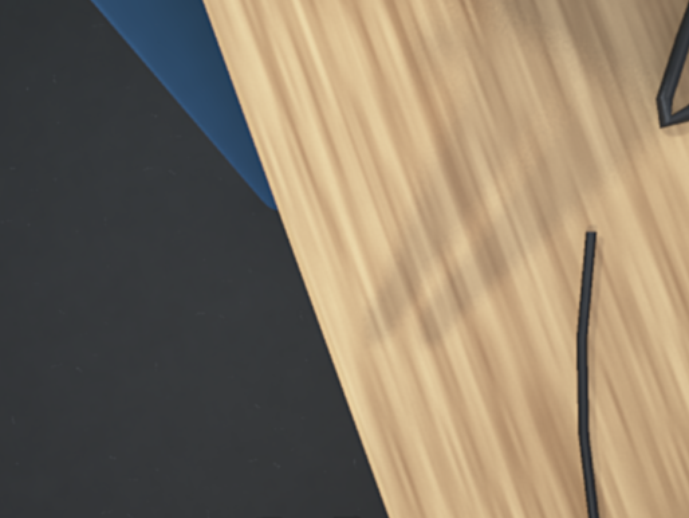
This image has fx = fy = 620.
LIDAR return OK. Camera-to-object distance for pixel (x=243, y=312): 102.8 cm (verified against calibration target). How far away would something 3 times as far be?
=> 308.4 cm
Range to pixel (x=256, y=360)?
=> roughly 102.4 cm
